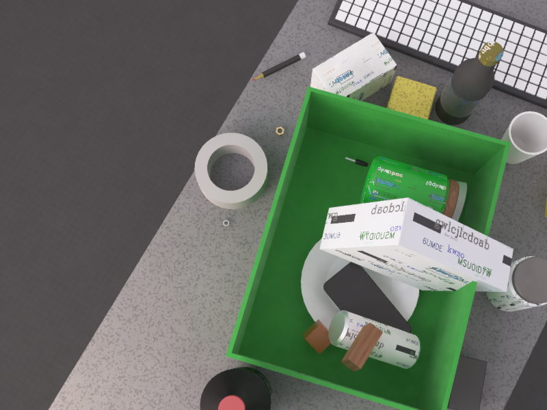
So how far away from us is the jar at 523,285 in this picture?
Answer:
1017 millimeters
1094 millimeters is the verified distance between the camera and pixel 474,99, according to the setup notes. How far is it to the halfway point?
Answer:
547 millimeters
